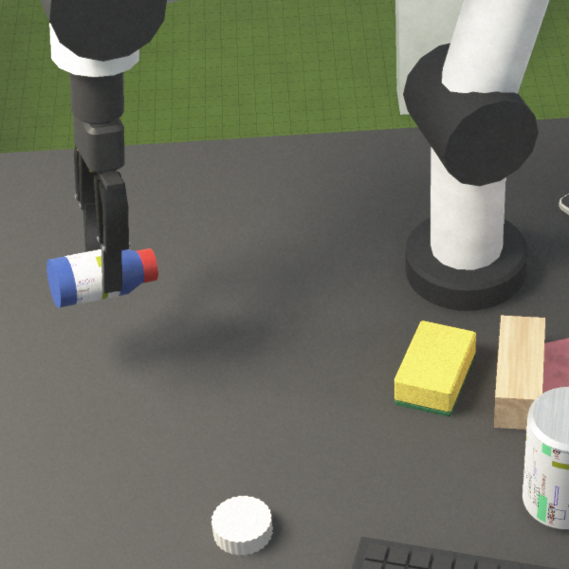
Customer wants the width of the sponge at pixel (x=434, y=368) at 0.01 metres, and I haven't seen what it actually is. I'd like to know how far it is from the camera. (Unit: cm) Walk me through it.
True span ≈ 6.0 cm
Edge pixels: (405, 356), (464, 380)
Span in the image = √((464 - 405)² + (380 - 356)²) = 64 px
Focal length ≈ 1650 px
Distance = focal length · true span / span in the image = 1650 · 6.0 / 64 = 154.7 cm
